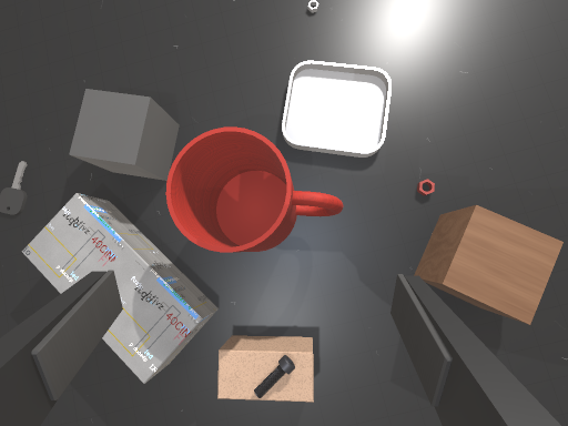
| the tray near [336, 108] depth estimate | 11.9 inches |
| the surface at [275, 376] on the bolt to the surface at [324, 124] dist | 8.8 inches |
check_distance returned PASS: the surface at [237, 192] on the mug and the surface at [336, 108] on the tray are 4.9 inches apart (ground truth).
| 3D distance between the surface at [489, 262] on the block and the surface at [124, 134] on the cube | 11.5 inches |
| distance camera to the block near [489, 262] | 8.6 inches |
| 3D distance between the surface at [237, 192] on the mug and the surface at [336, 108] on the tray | 4.9 inches |
